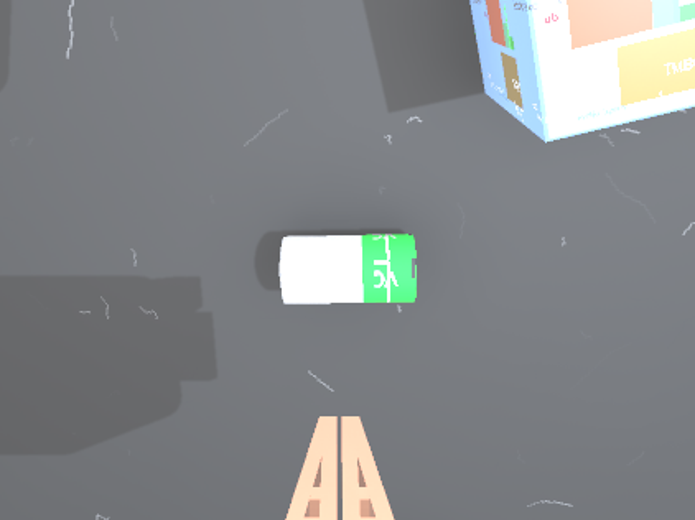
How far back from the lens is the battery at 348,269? Approx. 0.224m
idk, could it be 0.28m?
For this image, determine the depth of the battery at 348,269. Approx. 0.224m
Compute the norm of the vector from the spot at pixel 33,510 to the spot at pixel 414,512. Approx. 0.188m
